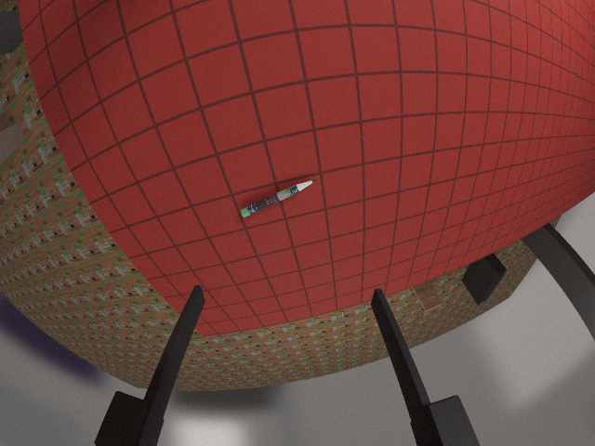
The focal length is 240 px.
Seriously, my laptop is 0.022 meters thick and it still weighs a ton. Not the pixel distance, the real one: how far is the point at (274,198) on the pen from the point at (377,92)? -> 0.171 meters
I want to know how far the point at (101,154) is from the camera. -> 0.208 meters
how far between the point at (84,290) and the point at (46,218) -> 0.844 meters
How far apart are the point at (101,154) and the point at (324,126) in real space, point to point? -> 0.266 meters
